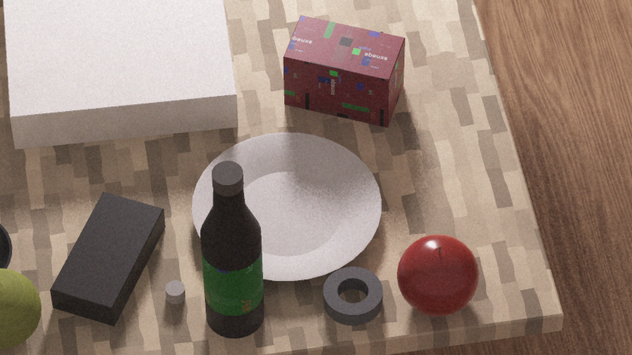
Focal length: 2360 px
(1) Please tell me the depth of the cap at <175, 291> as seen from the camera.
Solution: ~2.42 metres.
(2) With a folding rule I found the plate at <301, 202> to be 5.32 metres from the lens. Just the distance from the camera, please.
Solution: 5.32 metres.
